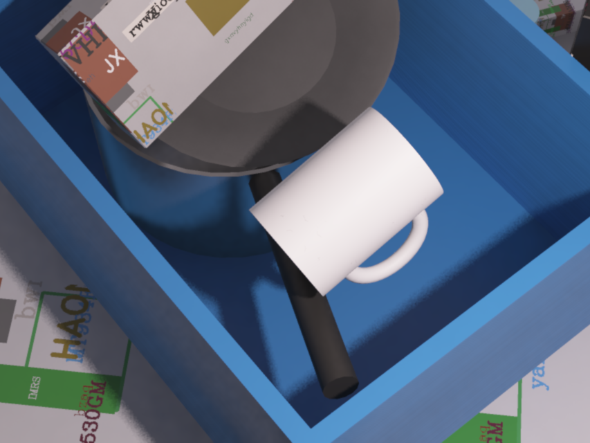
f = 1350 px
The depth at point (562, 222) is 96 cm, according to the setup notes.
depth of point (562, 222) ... 96 cm
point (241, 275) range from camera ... 96.5 cm
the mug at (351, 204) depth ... 75.7 cm
